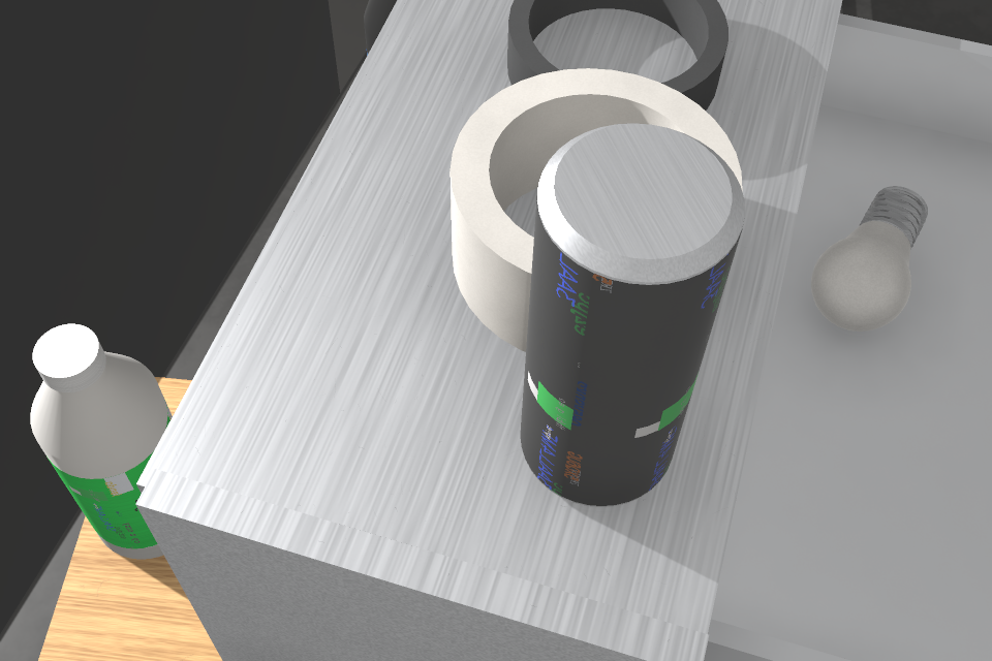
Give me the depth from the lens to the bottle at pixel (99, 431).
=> 0.55 m
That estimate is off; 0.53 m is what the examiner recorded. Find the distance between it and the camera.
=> 0.53 m
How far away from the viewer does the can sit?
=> 0.28 m
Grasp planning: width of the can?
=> 0.05 m
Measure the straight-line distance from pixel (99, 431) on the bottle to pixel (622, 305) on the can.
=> 0.33 m
